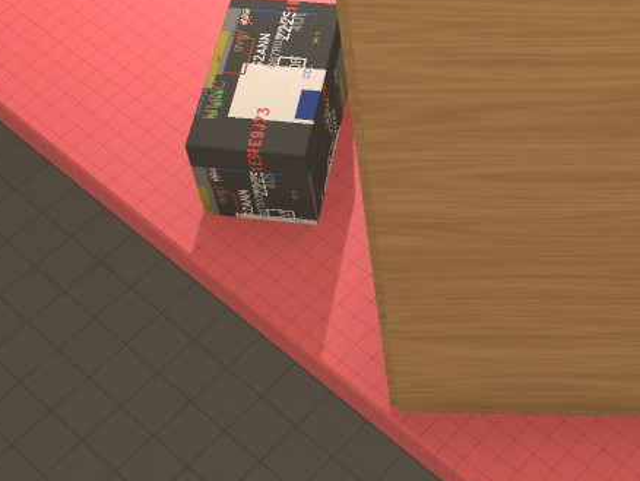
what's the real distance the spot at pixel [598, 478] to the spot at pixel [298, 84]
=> 0.294 m
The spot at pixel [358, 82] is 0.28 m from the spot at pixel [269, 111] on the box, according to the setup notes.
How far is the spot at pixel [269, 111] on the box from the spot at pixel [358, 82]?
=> 0.28 m
